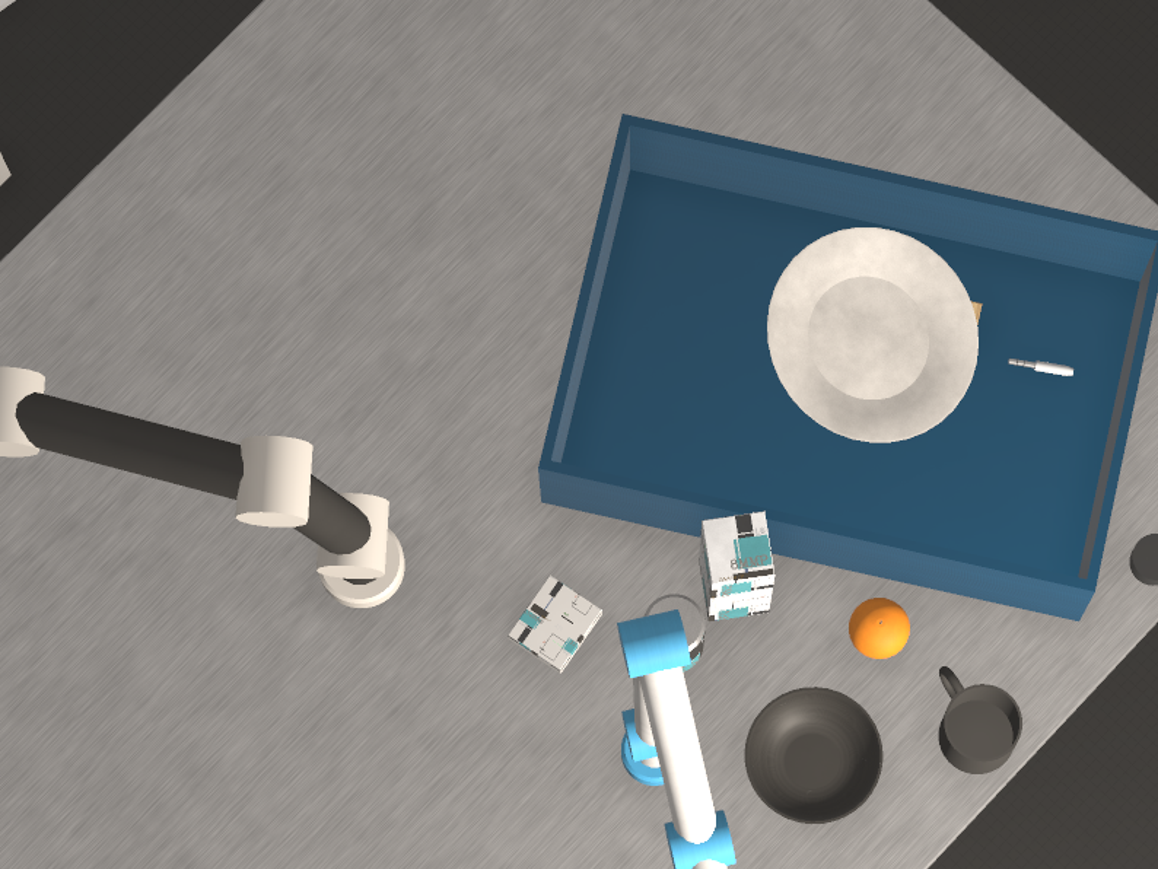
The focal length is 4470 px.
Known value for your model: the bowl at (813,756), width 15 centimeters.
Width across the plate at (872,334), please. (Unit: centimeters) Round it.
about 24 centimeters

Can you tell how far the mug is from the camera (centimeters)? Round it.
about 497 centimeters

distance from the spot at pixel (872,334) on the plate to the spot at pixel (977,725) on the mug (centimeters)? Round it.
about 45 centimeters

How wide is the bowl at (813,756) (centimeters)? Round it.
15 centimeters

